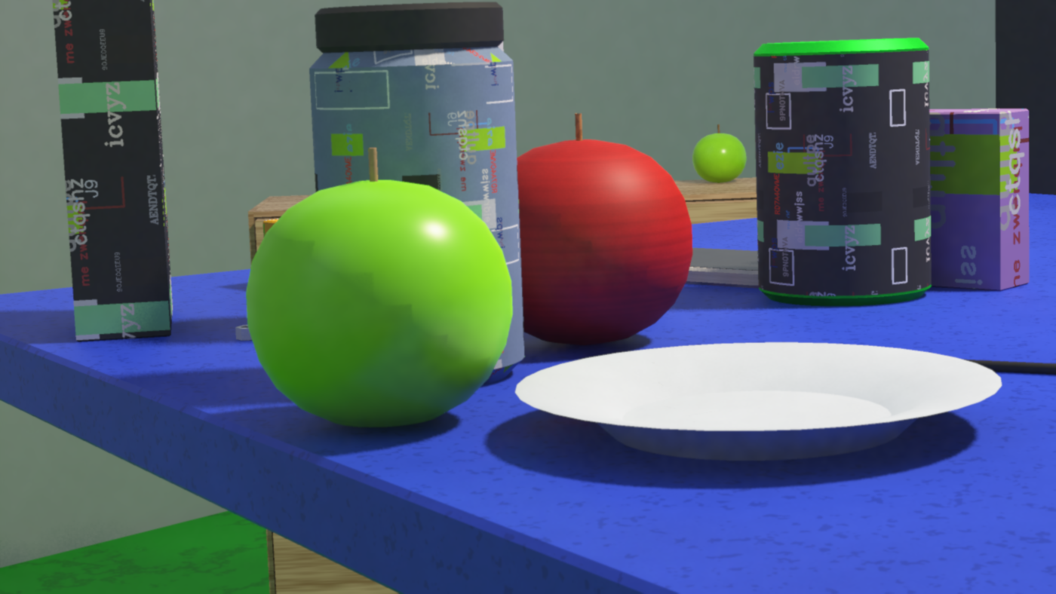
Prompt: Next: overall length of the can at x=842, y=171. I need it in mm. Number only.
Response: 109

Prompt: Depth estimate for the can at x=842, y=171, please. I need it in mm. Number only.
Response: 790

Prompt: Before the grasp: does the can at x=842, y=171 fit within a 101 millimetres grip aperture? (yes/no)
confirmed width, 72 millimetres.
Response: Yes.

